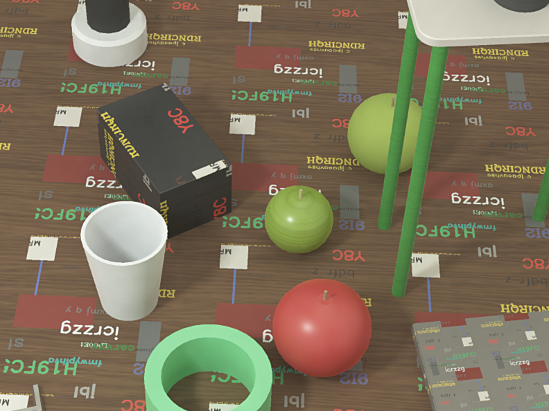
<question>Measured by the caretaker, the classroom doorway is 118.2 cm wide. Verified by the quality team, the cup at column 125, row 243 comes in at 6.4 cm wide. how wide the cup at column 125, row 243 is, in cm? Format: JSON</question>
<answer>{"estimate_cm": 6.4}</answer>
